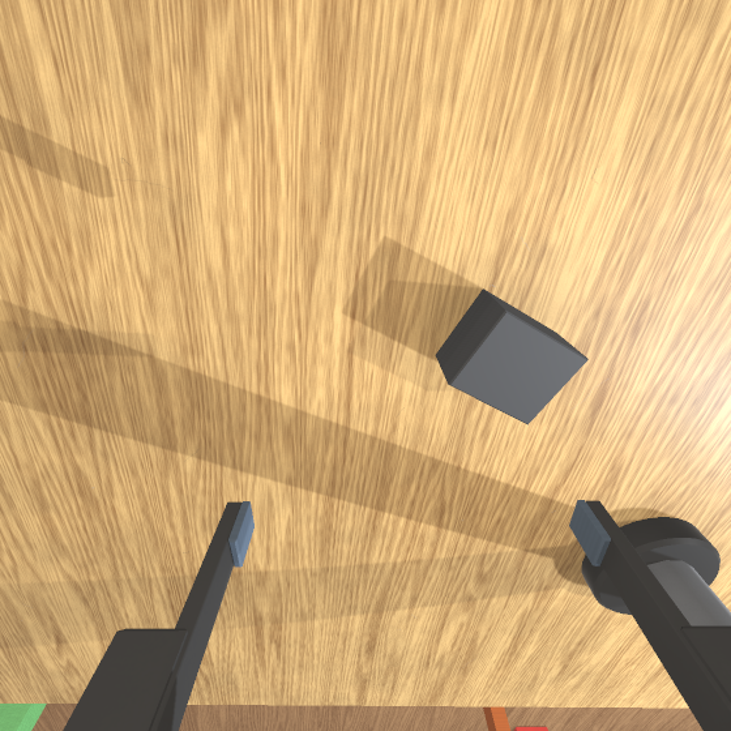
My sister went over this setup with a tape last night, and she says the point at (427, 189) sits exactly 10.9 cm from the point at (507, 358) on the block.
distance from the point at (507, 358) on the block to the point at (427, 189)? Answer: 10.9 cm.
